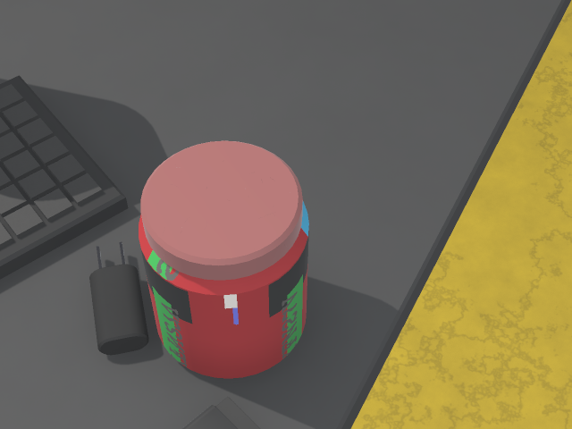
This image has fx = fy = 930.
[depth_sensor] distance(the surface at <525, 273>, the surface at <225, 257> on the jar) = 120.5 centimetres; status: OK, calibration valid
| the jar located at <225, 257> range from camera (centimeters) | 41.7 |
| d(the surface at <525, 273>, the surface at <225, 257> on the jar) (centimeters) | 120.5 |
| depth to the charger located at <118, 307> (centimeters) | 50.5 |
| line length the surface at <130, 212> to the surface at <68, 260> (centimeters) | 4.9 |
